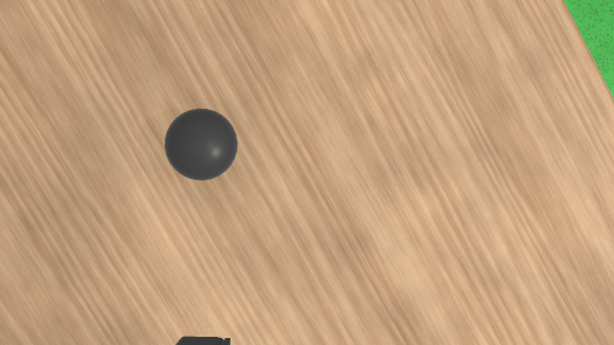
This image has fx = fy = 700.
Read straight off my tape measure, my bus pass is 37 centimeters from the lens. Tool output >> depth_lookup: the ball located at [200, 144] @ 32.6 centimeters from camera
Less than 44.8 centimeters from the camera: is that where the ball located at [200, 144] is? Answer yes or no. yes
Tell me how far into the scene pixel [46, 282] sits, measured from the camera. about 37.2 centimeters
